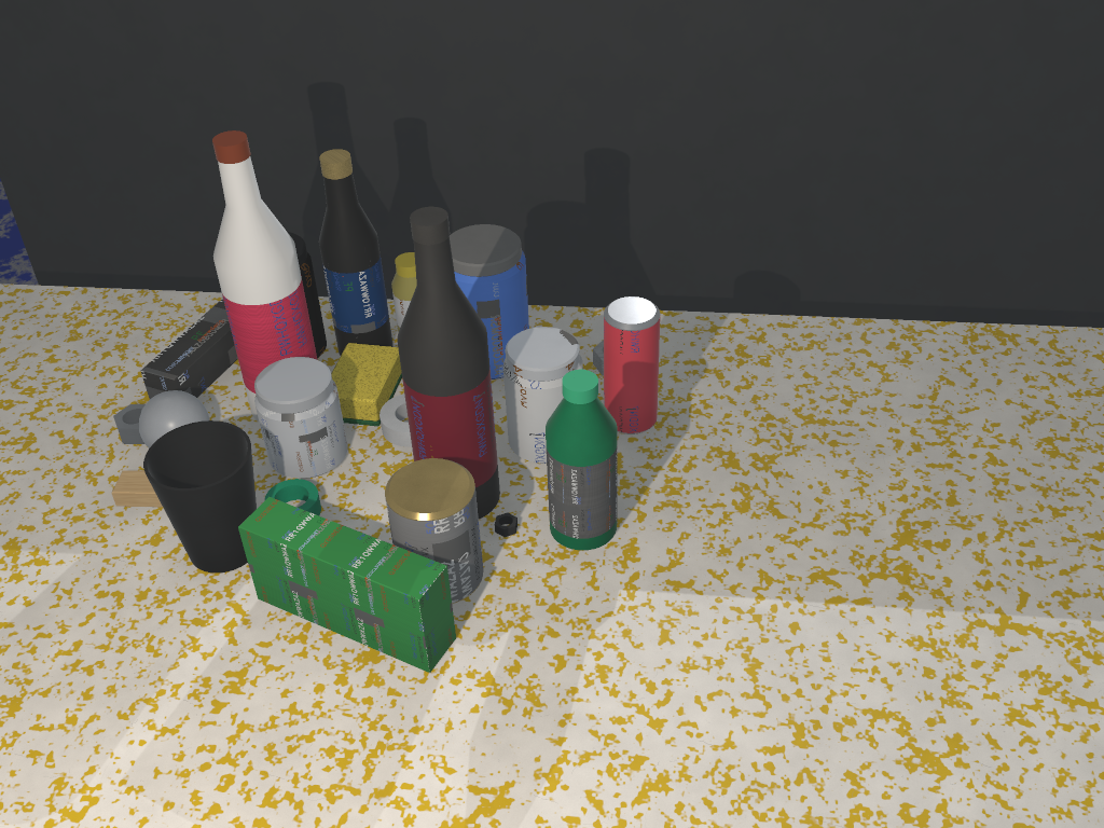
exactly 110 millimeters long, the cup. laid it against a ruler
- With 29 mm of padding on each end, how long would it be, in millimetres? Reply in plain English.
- It works out to 168 mm.
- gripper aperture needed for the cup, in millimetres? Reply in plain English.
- 76 mm wide.
